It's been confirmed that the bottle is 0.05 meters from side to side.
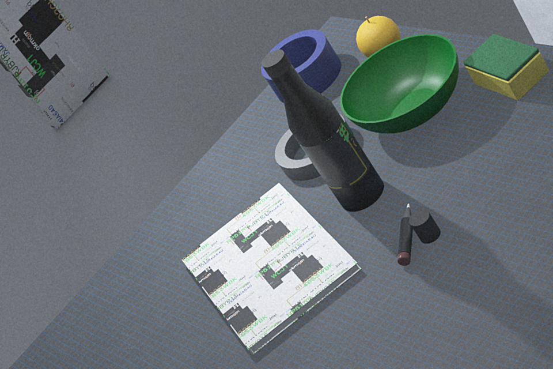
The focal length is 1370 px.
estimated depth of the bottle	1.37 meters
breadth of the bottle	0.05 meters
